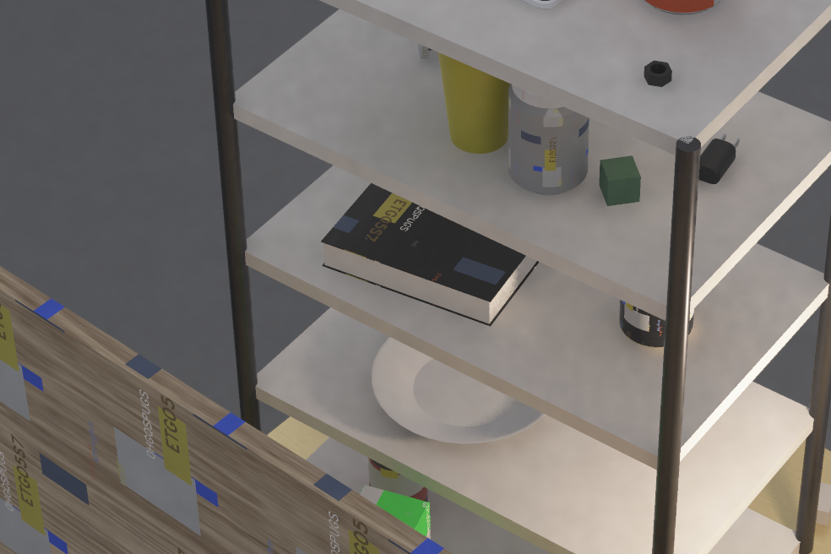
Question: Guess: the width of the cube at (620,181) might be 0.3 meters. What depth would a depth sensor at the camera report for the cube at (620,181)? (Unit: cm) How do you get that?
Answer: Physical span ≈ 3.5 cm
Edges: (599, 183), (640, 177)
Span in pixels = √((640 − 599)² + (183 − 177)²) = 41 px
Focal length ≈ 2650 px
Distance from the camera = focal length × physical span / span in pixels = 2650 × 3.5 / 41 = 226.2 cm
